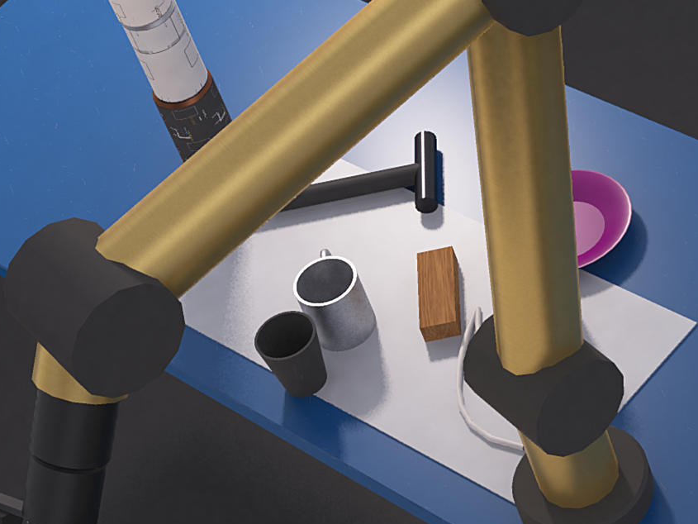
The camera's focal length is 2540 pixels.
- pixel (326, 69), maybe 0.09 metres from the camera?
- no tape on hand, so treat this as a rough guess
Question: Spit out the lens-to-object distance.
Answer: 2.1 metres.

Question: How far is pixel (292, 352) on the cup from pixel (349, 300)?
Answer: 0.09 metres.

